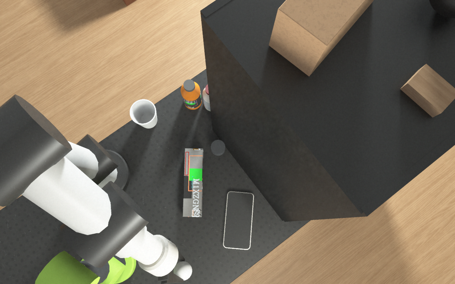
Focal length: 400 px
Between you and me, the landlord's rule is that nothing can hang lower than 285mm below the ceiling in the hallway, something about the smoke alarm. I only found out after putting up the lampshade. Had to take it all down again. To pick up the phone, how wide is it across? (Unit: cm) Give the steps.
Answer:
Distance: about 109.1 cm
Opposite edges: (225, 219), (252, 221)
Size in pixels = sqrt((252 - 225)^2 + (221 - 219)^2) = 27 px
Actual size = distance * size in pixels / focal length = 109.1 * 27 / 400 = 7.4 cm
